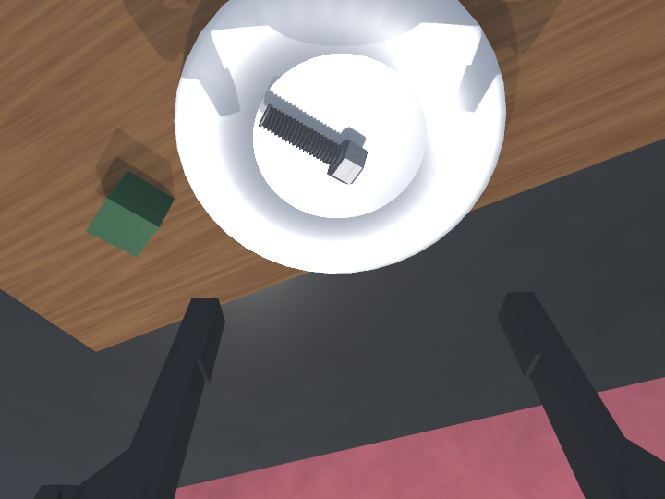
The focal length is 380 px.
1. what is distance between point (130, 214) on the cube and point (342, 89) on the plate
12.2 cm
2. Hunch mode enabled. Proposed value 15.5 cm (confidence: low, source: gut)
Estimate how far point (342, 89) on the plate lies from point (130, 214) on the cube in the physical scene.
12.2 cm
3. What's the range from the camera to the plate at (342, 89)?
18 cm
